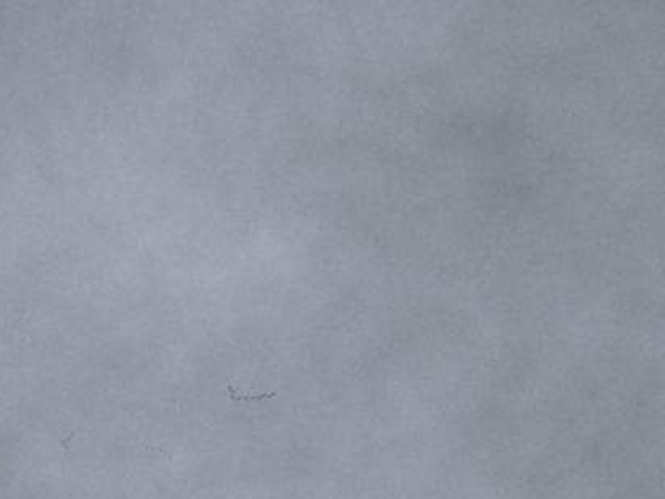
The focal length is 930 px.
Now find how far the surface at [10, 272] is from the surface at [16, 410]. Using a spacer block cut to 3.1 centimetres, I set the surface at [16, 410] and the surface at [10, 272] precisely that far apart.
3.1 centimetres
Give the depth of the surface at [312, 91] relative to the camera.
16.6 centimetres
